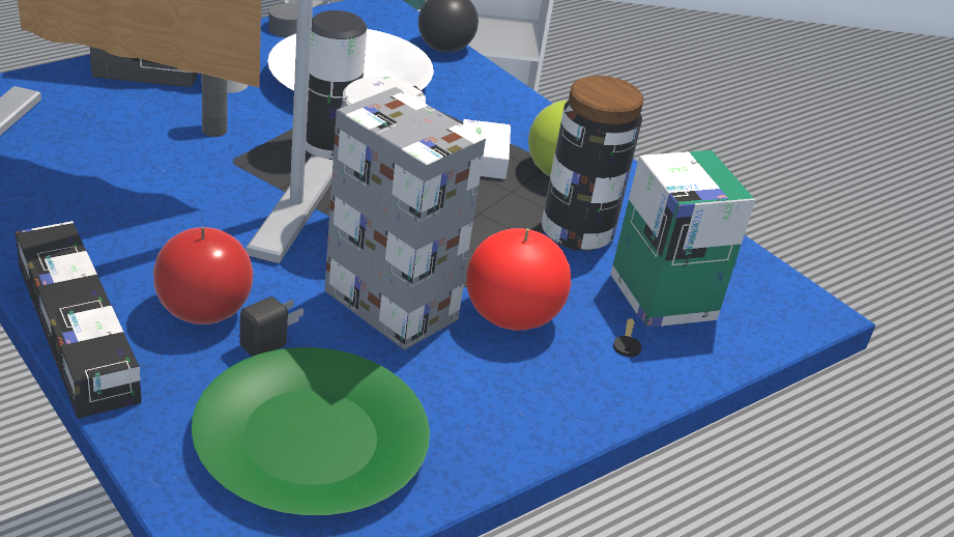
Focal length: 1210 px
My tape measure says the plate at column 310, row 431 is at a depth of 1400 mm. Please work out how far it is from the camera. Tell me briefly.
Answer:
1400 mm.
